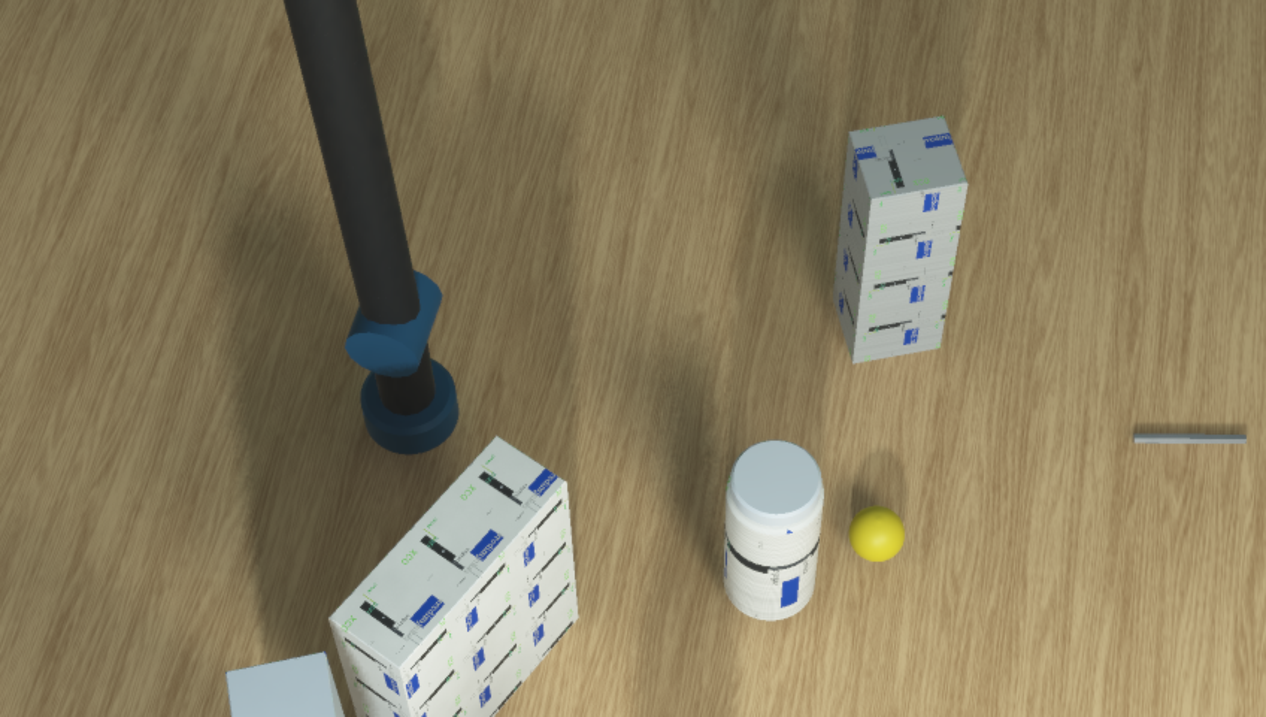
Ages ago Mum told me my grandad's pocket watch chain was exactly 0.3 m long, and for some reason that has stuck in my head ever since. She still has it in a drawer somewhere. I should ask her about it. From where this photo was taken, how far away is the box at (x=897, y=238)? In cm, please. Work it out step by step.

True span ≈ 8.7 cm
Edge pixels: (840, 234), (956, 245)
Span in the image = √((956 − 840)² + (245 − 234)²) = 117 px
Focal length ≈ 2280 px
Depth = focal length × true span / span in the image = 2280 × 8.7 / 117 = 169.5 cm
